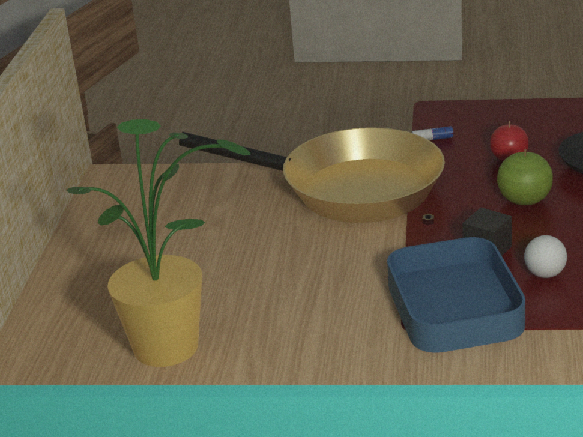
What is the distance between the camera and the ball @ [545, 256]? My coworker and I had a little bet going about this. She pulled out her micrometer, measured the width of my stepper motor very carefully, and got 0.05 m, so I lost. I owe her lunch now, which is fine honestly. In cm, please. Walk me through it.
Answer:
True span ≈ 5.5 cm
Opposite edges: (524, 256), (566, 256)
Span in pixels = 566 − 524 = 42 px
Focal length ≈ 1310 px
Distance from the camera = focal length × true span ÷ span in pixels = 1310 × 5.5 ÷ 42 = 171.5 cm
